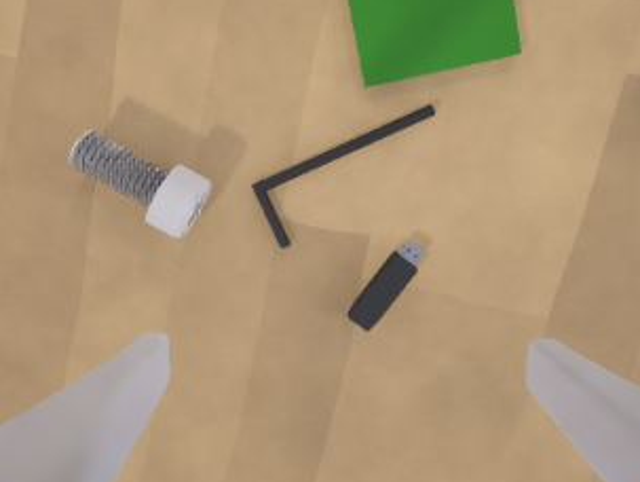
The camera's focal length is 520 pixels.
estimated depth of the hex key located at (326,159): 19.8 cm
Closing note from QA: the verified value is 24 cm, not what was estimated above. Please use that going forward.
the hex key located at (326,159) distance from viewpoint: 24 cm
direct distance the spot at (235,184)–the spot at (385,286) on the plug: 8.6 cm
